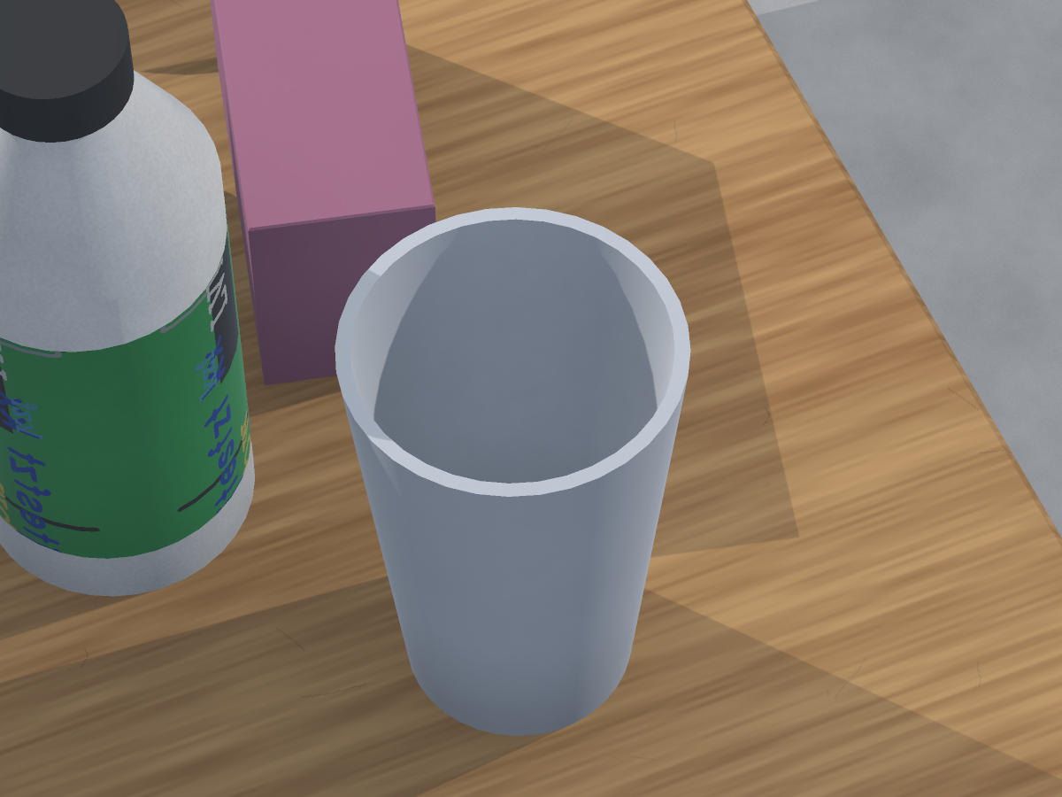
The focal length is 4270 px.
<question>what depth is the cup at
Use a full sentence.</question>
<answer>The distance between the lens and the cup is 87.9 centimetres.</answer>
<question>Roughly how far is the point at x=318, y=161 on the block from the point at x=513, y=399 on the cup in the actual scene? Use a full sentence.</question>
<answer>A string stretched from the point at x=318, y=161 on the block to the point at x=513, y=399 on the cup would measure 7.2 centimetres.</answer>
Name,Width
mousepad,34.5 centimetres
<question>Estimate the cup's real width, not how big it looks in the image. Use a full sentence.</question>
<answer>The cup has a width of 6.4 centimetres.</answer>
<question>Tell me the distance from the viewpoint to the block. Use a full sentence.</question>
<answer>Along the camera's viewing axis, the block is 90.8 centimetres out.</answer>
